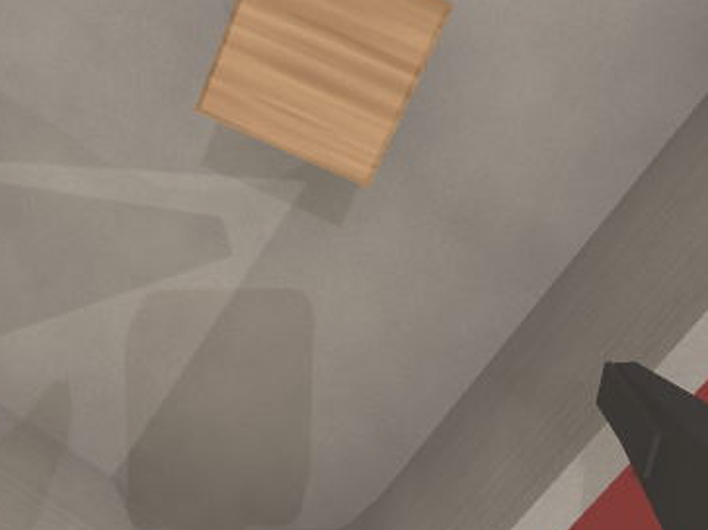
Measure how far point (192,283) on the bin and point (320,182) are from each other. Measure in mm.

The distance is about 40 millimeters.

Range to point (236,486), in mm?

171 millimeters.

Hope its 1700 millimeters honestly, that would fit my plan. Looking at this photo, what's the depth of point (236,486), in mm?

The depth is 171 millimeters.

